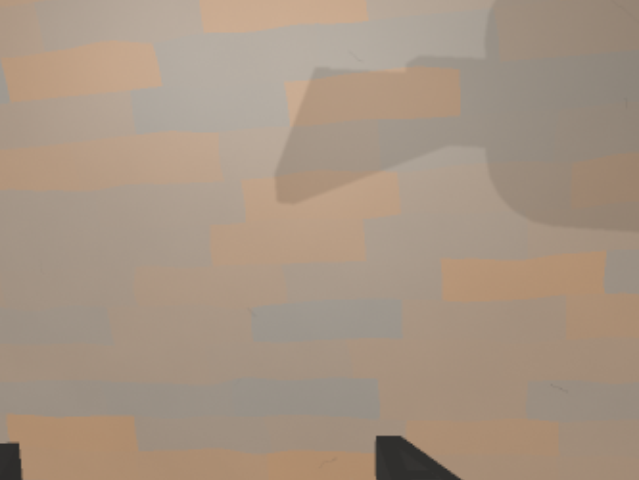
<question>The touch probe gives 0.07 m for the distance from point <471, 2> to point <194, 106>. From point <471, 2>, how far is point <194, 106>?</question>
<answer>0.07 m</answer>
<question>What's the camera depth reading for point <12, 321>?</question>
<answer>roughly 0.252 m</answer>
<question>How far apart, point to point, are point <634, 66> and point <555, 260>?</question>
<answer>roughly 0.05 m</answer>
